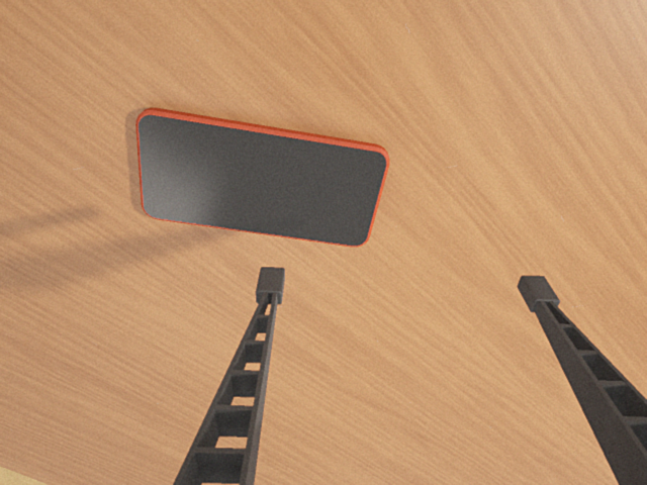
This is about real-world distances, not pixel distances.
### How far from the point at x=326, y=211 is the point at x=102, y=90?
13.9 cm

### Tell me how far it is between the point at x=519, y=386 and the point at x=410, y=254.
17.3 cm

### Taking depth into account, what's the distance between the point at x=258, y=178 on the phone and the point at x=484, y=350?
22.5 cm

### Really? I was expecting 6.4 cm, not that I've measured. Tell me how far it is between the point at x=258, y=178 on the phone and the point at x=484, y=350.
22.5 cm

